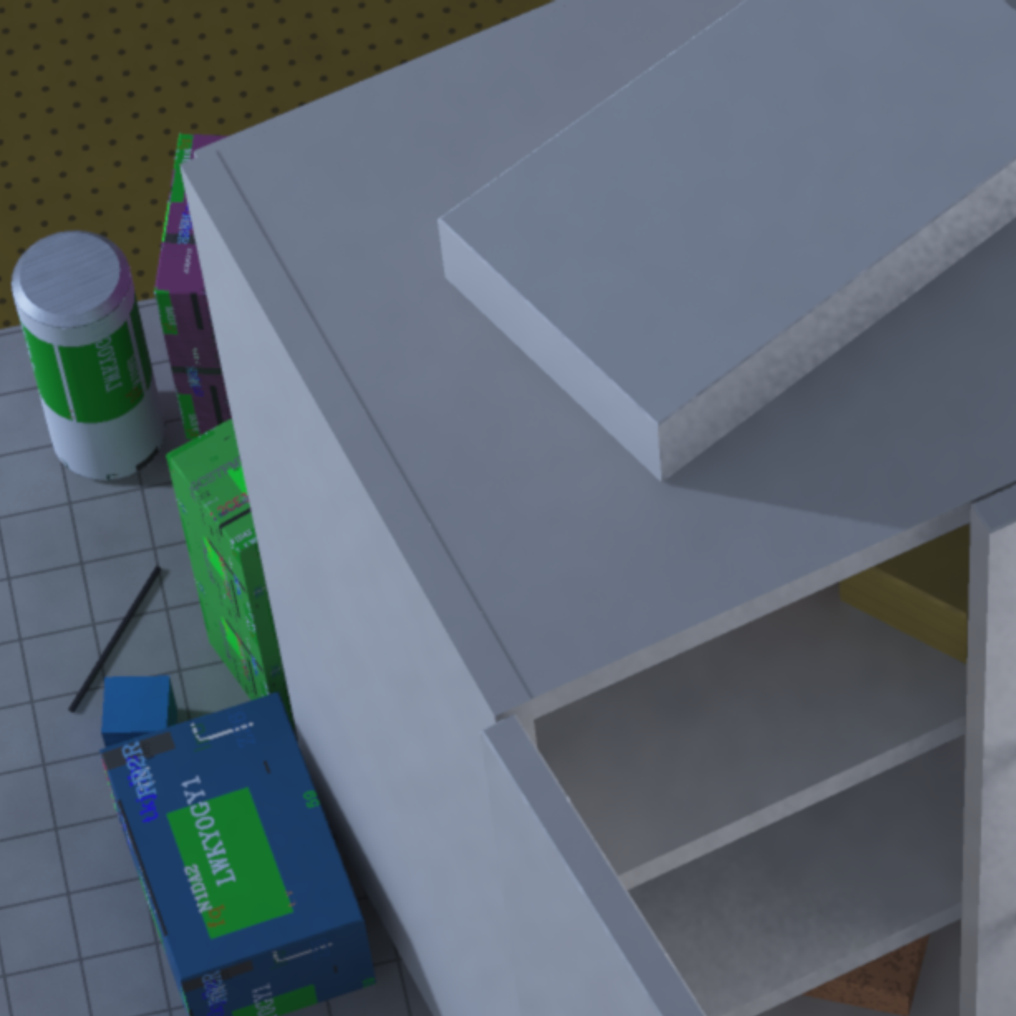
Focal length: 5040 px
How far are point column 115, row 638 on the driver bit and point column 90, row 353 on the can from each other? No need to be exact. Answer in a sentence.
That's roughly 14 centimetres.

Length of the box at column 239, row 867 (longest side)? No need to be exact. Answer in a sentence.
It's 14 centimetres long.

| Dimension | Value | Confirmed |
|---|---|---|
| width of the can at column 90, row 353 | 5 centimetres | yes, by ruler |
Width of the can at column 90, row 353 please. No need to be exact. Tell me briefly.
5 centimetres wide.

